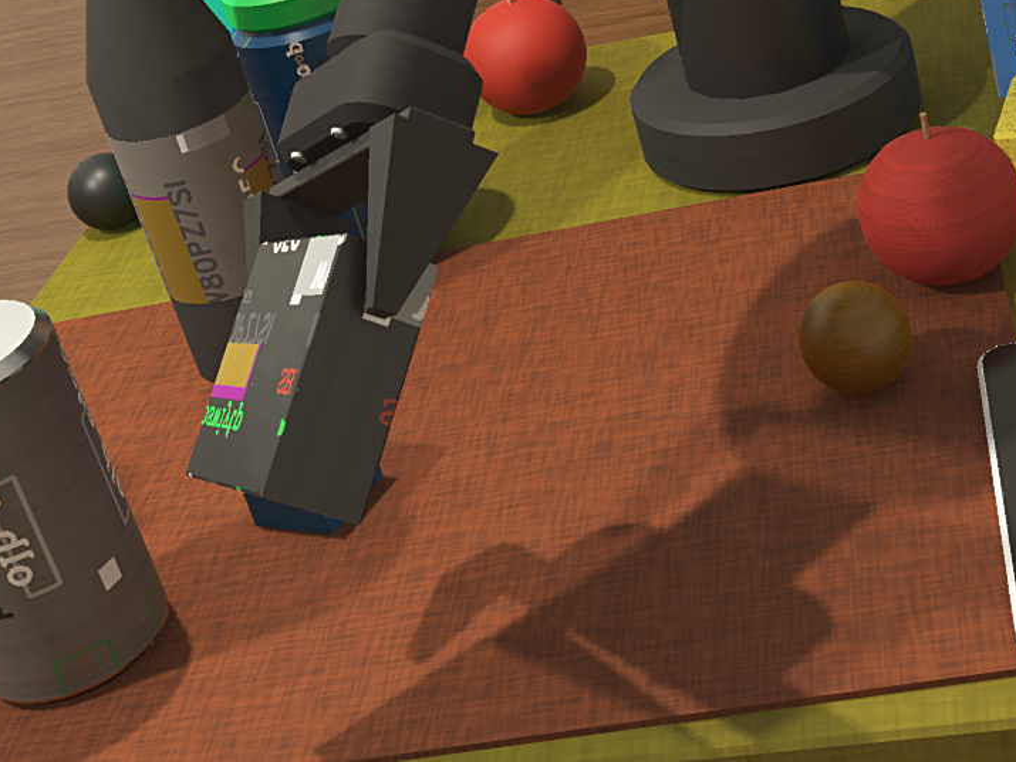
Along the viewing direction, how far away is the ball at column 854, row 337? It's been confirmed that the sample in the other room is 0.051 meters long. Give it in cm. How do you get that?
Actual size ≈ 3.9 cm
Endpoints: (799, 337), (911, 337)
Size in the image = 911 - 799 = 112 px
Focal length ≈ 1960 px
Distance = focal length · actual size / size in the image = 1960 · 3.9 / 112 = 68.2 cm
